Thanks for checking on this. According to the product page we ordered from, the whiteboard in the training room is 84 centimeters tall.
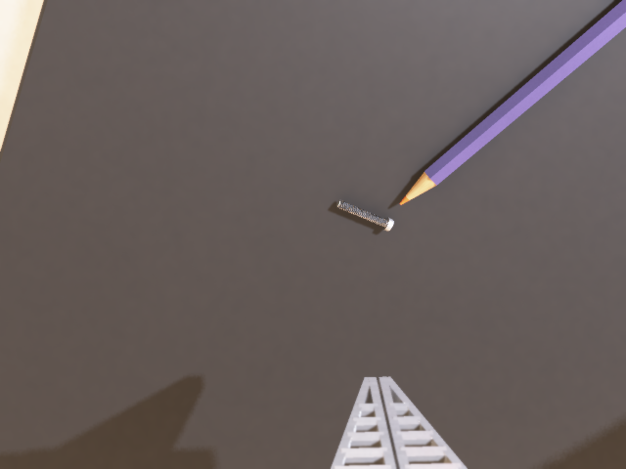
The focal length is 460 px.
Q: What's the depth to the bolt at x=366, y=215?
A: 21.4 centimeters.
